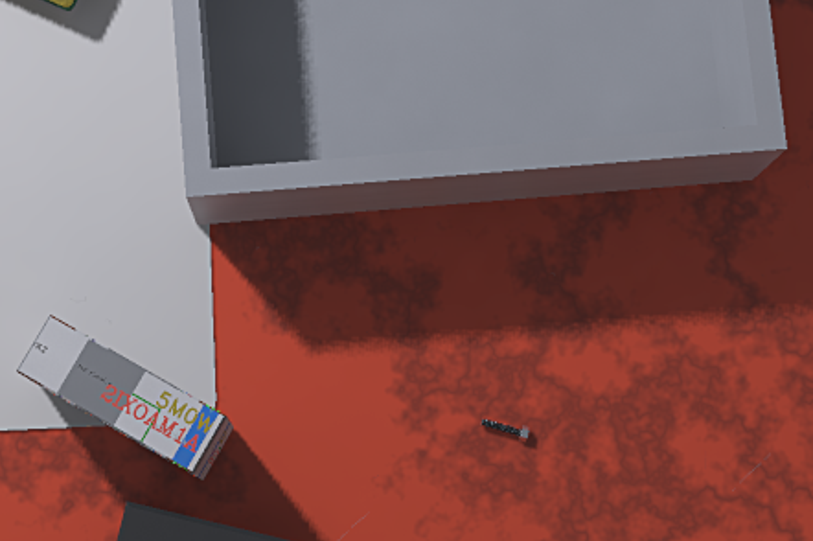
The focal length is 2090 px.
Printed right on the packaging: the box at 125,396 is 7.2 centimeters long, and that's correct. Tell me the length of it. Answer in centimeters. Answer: 7.2 centimeters
